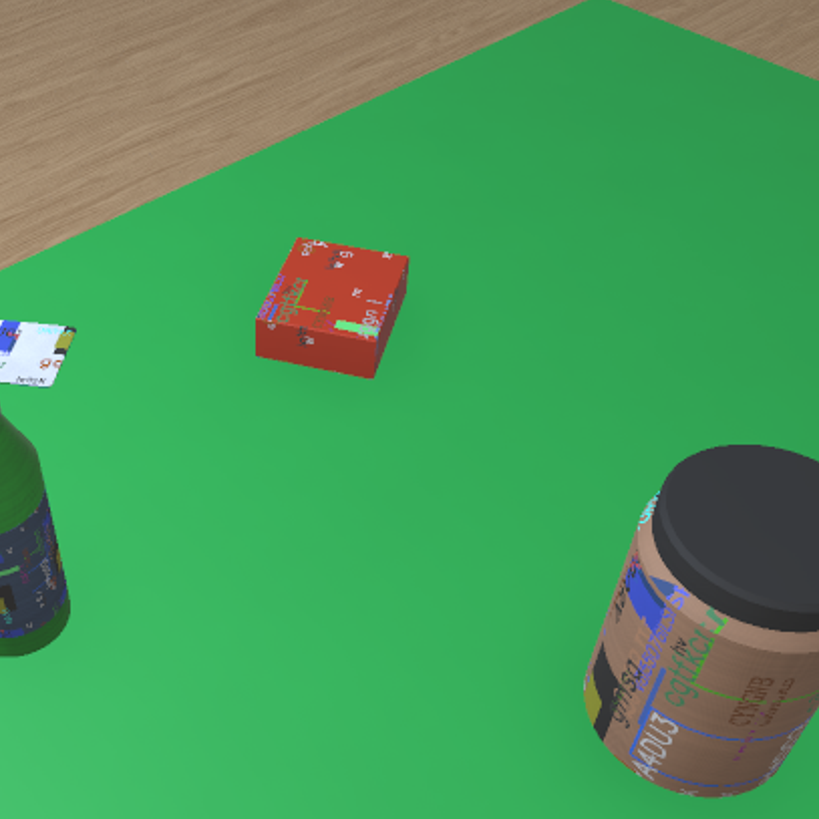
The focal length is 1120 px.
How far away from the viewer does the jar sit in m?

Depth: 0.376 m.

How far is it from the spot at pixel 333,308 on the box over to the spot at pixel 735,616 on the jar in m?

About 0.315 m apart.

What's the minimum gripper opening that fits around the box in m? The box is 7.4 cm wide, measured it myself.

0.074 m, as you mentioned.

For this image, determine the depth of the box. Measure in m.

0.636 m from the camera.

